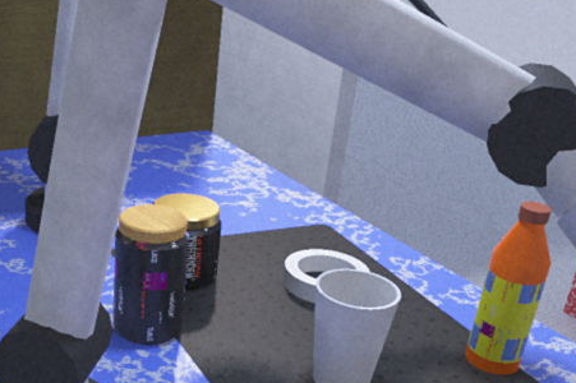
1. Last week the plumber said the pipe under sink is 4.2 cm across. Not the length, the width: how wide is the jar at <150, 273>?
7.4 cm
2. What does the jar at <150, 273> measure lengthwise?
14.7 cm
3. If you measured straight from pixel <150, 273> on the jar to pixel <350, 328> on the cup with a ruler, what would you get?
20.9 cm
